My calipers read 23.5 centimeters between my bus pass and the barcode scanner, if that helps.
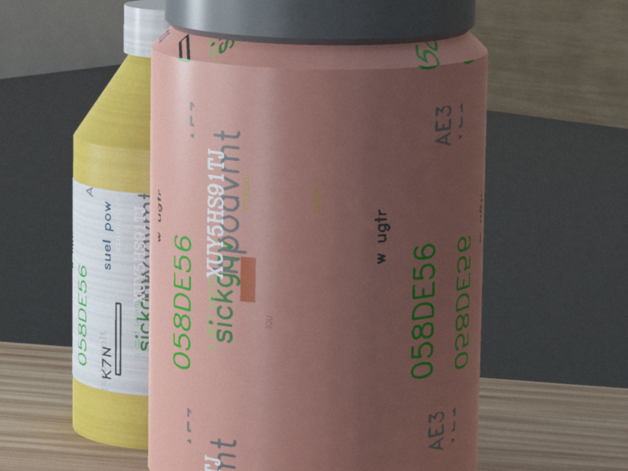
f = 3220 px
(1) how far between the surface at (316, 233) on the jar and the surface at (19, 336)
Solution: 210.4 centimeters
